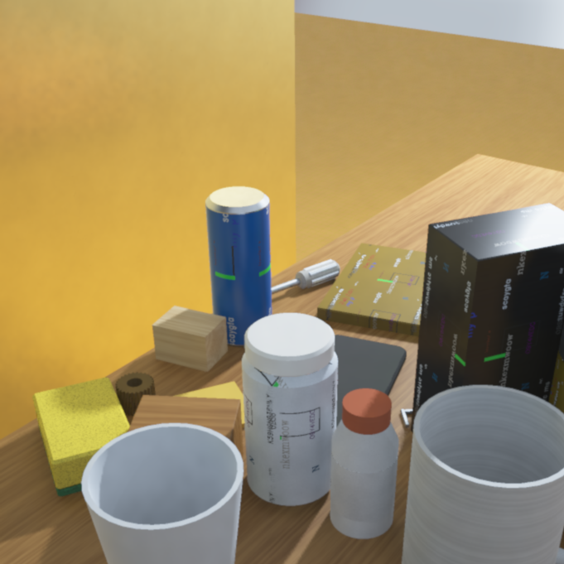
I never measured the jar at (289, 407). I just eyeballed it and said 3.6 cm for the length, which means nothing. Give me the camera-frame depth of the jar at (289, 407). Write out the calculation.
Real size ~ 12.8 cm
Edge pixels: (289, 313), (289, 505)
Size in pixels = 505 - 313 = 192 px
Focal length ~ 800 px
Distance = focal length * real size / size in pixels = 800 * 12.8 / 192 = 53.3 cm
